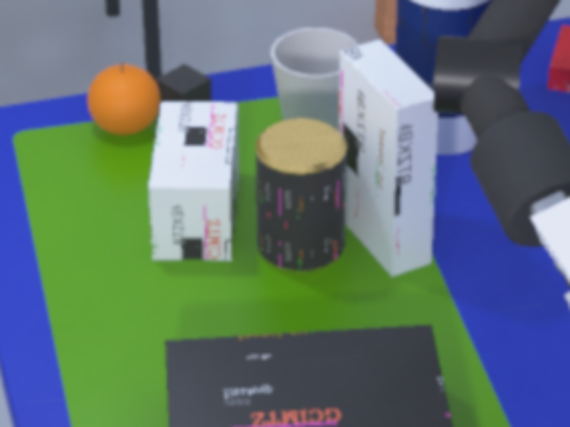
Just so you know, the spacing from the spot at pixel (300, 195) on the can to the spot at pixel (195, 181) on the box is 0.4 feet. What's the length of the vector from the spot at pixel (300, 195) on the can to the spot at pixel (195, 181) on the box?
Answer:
0.4 feet
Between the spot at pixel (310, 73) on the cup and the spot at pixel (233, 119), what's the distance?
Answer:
0.6 feet
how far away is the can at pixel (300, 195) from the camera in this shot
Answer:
7.3 feet
